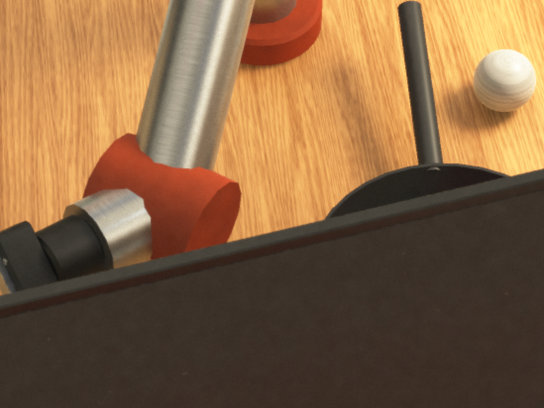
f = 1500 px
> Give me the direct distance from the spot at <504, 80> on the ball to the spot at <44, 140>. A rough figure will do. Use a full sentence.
The straight-line distance between the spot at <504, 80> on the ball and the spot at <44, 140> is 42 centimetres.
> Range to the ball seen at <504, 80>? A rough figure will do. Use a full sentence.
The ball seen at <504, 80> has a depth from the camera of 133 centimetres.
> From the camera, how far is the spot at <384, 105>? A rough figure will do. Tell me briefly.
The spot at <384, 105> sits 138 centimetres from the camera.
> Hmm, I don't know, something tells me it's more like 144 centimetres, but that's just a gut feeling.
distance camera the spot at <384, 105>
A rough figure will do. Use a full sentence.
The distance between the lens and the spot at <384, 105> is 138 centimetres.
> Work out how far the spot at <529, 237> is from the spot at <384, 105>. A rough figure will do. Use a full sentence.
Going straight from the spot at <529, 237> to the spot at <384, 105> covers 55 centimetres.
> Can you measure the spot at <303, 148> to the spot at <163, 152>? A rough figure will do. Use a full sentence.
The 3D distance between the spot at <303, 148> and the spot at <163, 152> comes to 22 centimetres.
